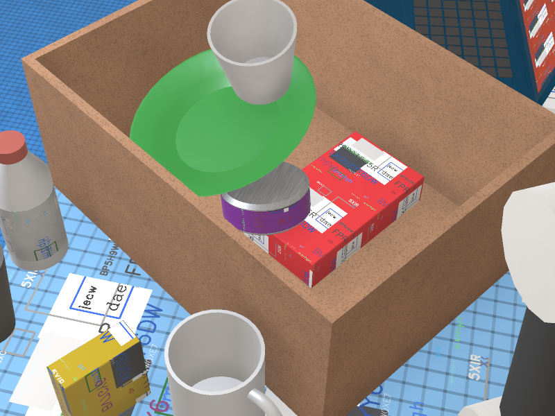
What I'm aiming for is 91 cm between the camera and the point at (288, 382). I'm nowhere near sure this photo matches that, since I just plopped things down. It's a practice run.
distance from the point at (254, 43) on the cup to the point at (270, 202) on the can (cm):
17
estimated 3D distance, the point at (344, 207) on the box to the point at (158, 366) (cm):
24
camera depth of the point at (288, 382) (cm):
74
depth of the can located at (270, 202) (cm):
81
